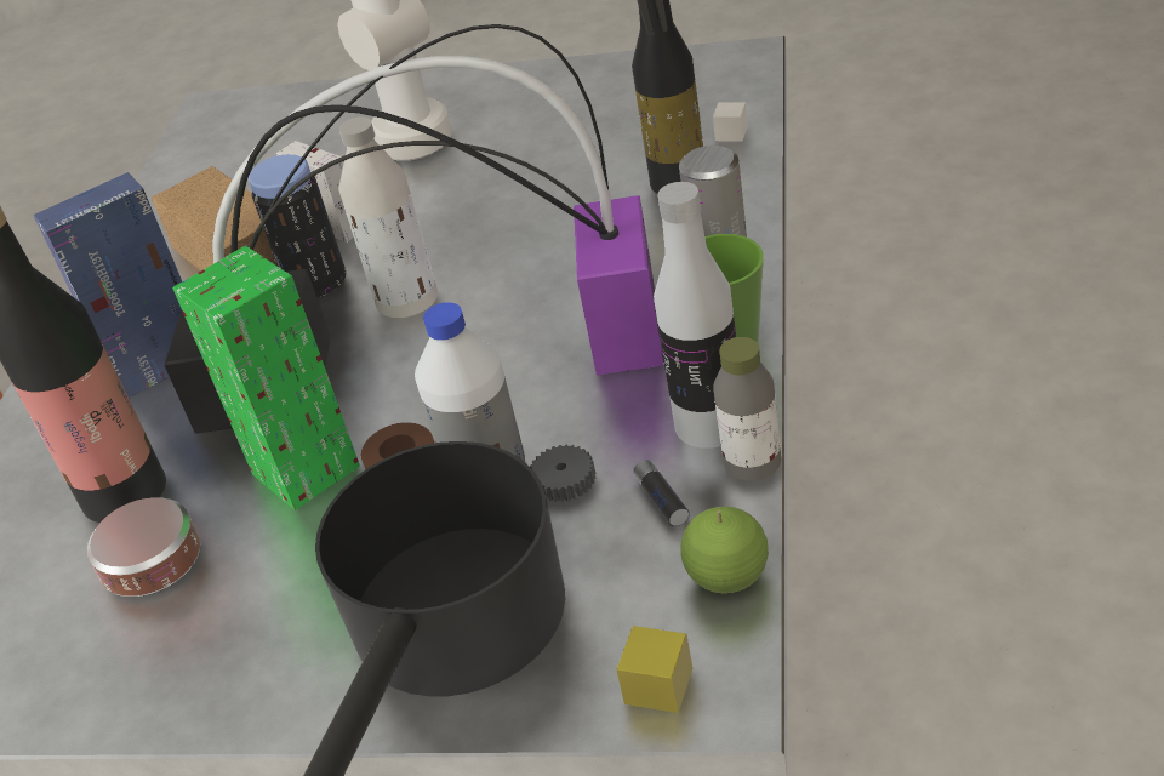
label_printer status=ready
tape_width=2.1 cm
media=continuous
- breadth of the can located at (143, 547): 8 cm.
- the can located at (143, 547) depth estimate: 116 cm.
